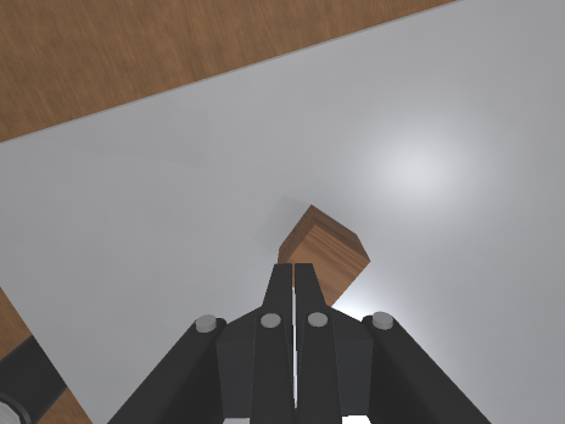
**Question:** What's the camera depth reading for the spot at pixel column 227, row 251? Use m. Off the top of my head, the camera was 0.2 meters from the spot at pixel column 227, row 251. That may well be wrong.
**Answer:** 0.287 meters

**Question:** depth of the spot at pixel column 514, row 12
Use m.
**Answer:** 0.212 meters

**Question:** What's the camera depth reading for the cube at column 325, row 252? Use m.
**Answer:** 0.222 meters

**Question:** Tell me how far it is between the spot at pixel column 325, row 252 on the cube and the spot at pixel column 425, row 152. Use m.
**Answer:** 0.128 meters

